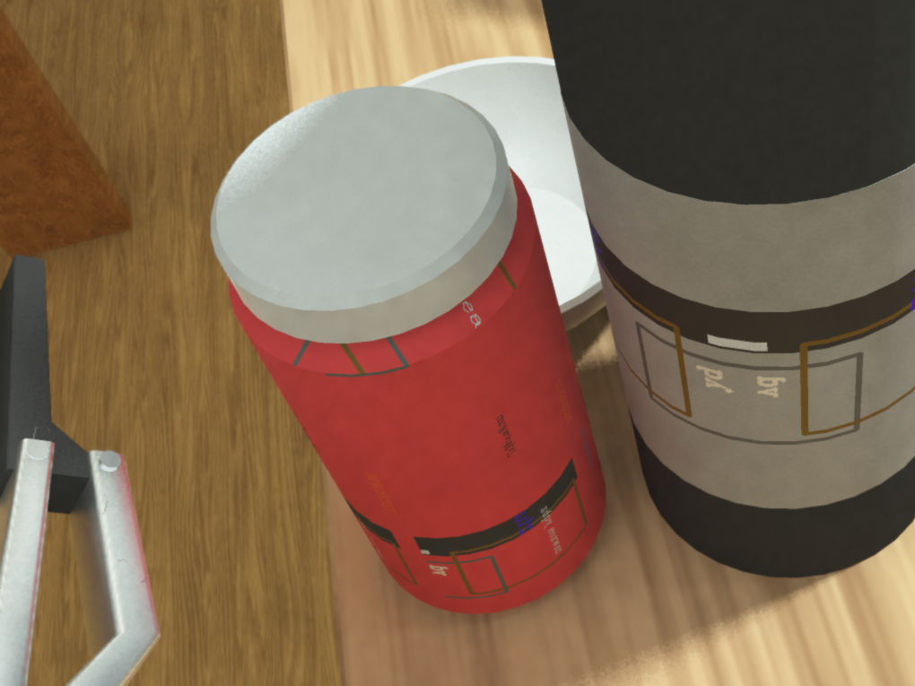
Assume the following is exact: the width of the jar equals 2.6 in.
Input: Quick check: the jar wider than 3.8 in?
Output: Nope.
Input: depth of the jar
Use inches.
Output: Approx. 10.2 in.
